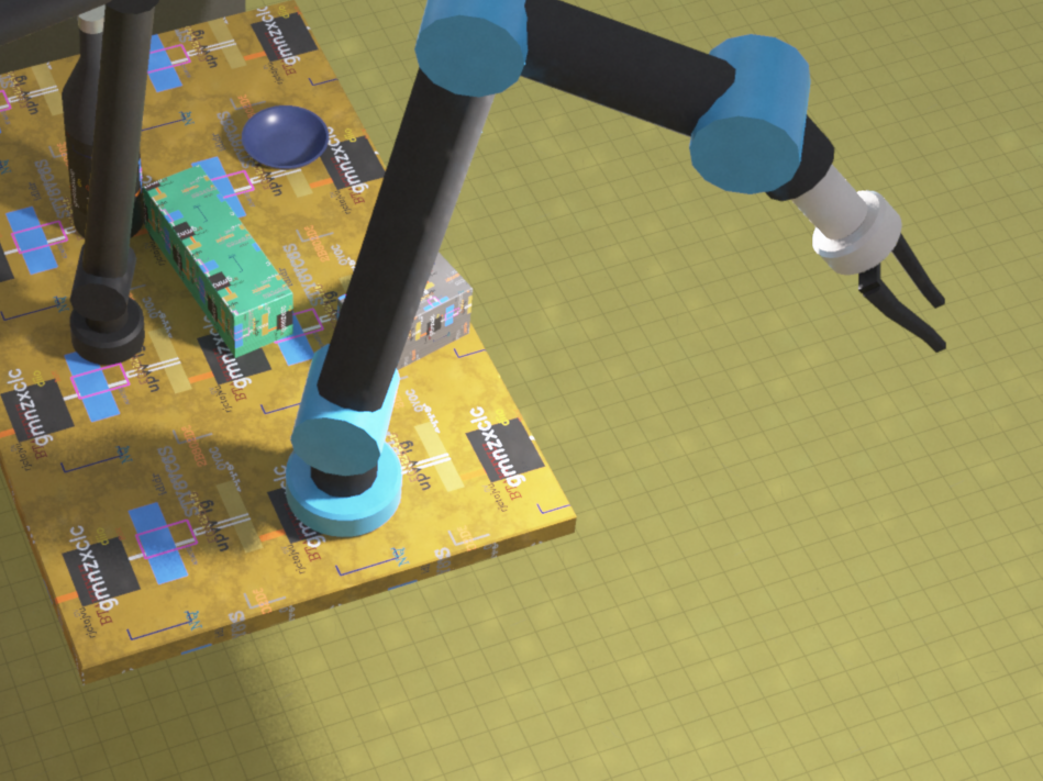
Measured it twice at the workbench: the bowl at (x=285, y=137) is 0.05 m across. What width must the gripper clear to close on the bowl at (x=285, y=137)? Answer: 0.05 m
